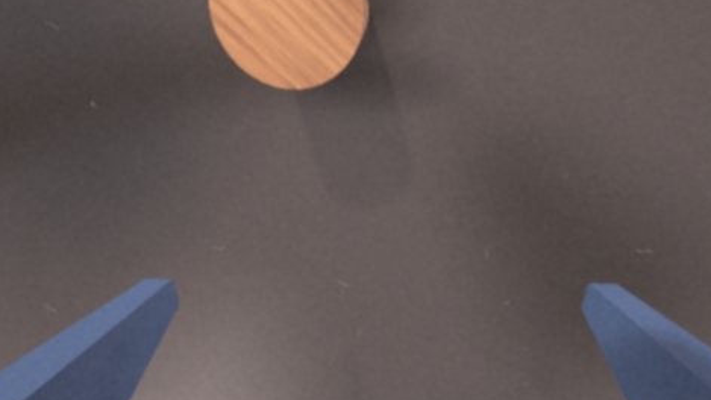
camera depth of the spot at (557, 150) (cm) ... 20
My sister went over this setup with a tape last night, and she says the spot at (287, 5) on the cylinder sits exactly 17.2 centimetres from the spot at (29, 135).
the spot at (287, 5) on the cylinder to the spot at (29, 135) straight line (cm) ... 17.2
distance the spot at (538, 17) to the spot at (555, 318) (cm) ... 18.7
